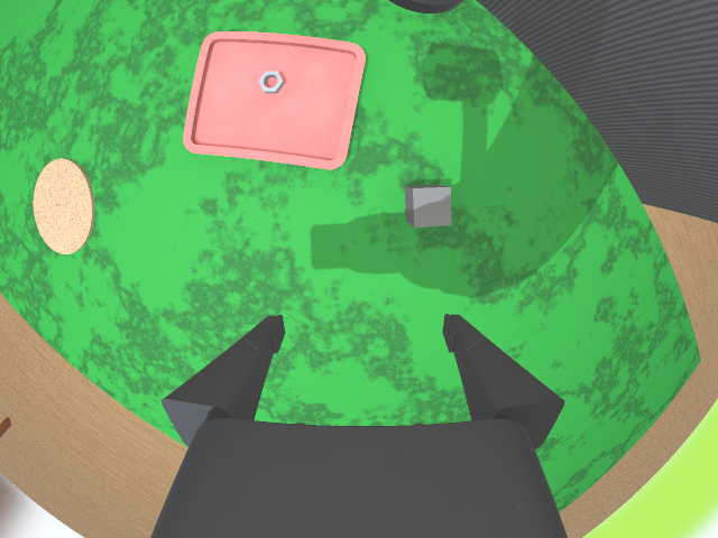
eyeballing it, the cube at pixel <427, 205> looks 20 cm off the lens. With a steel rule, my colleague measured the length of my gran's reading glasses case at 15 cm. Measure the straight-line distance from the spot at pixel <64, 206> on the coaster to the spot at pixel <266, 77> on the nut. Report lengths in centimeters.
23 cm
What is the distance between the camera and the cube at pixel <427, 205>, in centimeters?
22.8 cm
